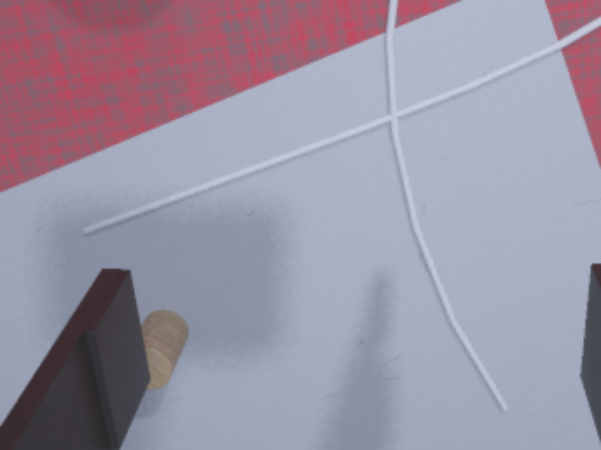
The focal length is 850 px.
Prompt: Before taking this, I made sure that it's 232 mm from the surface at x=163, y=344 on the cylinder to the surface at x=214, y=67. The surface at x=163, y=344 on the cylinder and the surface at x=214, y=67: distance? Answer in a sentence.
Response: The segment joining the surface at x=163, y=344 on the cylinder and the surface at x=214, y=67 has a length of 232 mm.

